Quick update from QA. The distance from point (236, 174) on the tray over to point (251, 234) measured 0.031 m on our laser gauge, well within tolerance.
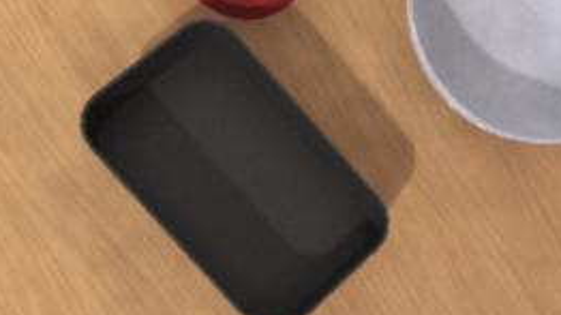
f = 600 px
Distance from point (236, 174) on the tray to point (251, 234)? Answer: It comes to 0.031 m.
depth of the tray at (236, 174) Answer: 0.306 m.
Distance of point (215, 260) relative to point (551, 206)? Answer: Straight line: 0.187 m.
